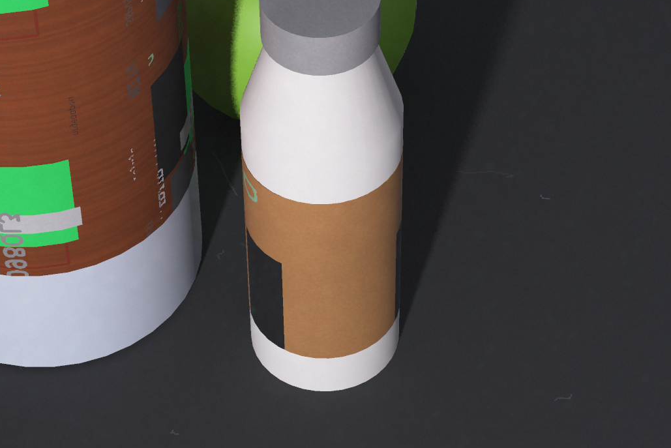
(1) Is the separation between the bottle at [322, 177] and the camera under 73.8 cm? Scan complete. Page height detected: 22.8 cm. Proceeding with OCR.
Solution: Yes.
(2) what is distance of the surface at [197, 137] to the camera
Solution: Around 76 cm.
